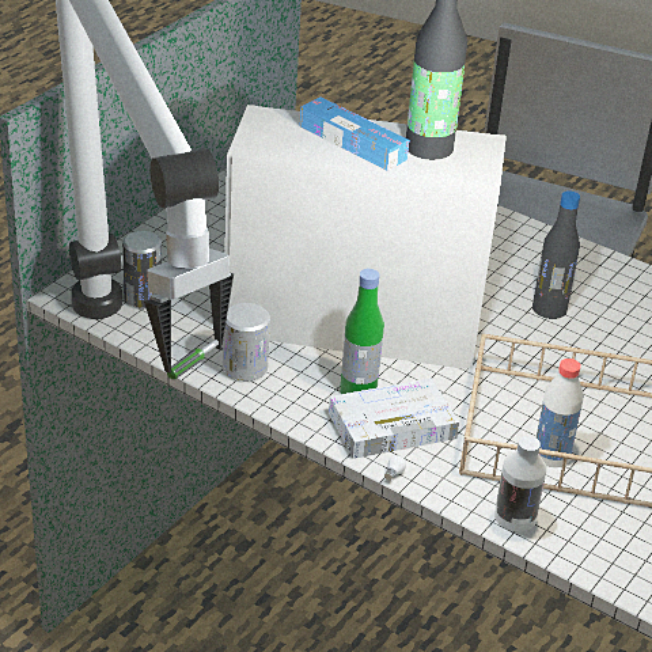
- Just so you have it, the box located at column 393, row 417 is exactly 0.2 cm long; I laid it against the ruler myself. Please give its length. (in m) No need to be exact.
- It looks closer to 0.2m, so I'd double-check that 0.2 cm.
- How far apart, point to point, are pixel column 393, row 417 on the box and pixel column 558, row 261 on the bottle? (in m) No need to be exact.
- 0.4m or so.
